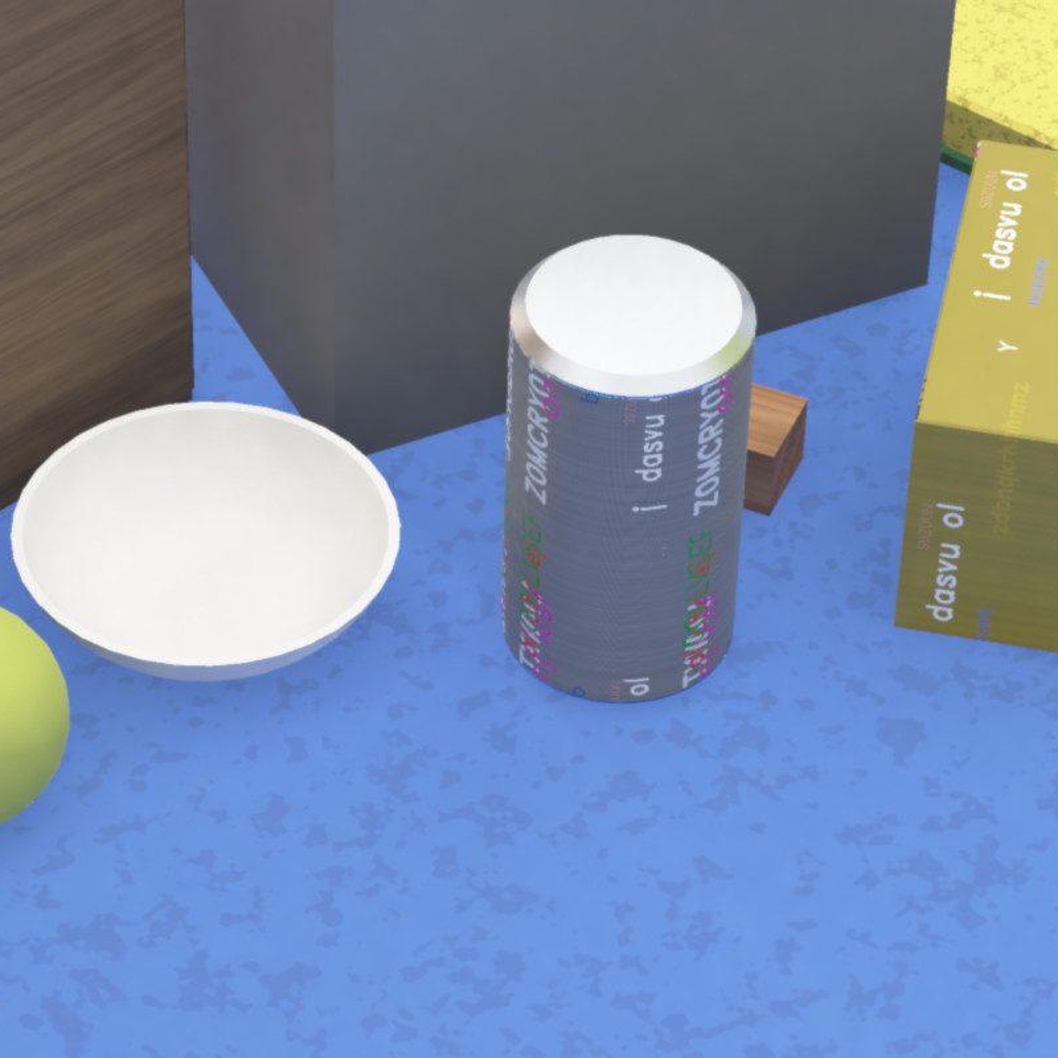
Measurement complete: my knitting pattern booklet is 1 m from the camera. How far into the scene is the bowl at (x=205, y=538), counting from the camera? The bowl at (x=205, y=538) sits about 1.45 m away.
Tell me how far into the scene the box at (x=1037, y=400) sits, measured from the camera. Roughly 1.39 m.
